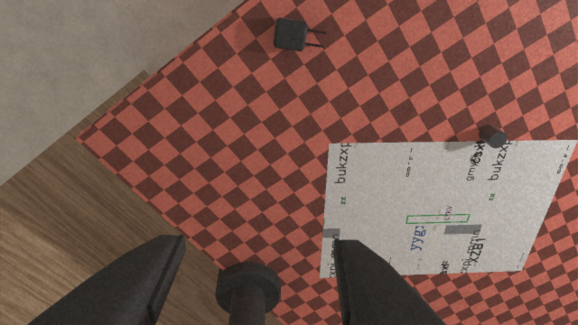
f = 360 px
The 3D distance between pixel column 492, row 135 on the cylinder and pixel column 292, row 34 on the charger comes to 243 millimeters.
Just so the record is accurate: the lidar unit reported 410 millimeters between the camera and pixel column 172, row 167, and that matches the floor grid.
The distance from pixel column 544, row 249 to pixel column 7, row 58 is 1468 millimeters.
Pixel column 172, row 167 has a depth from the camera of 410 millimeters.
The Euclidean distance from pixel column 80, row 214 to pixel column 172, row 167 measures 336 millimeters.
